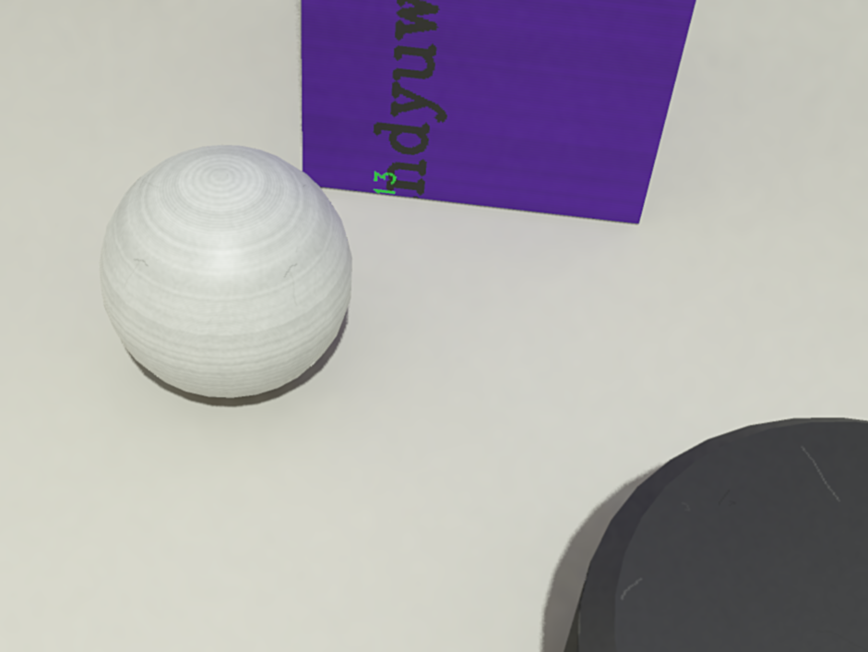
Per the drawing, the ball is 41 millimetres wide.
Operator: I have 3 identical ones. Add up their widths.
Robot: That comes to 123 millimetres.
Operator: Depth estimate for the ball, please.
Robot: 208 millimetres from the camera.
